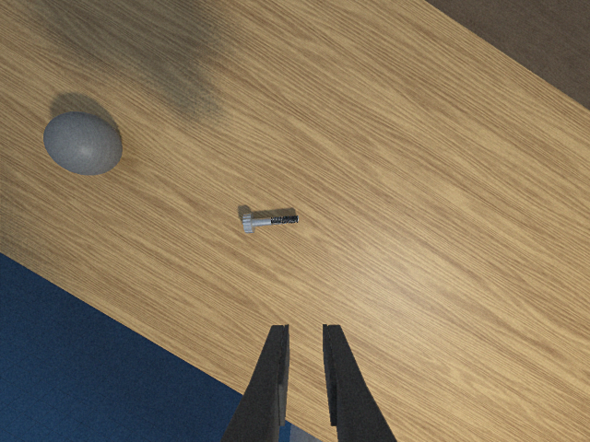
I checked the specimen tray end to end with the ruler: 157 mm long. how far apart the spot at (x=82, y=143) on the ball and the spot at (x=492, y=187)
approx. 437 mm
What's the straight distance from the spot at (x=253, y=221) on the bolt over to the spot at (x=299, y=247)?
approx. 65 mm
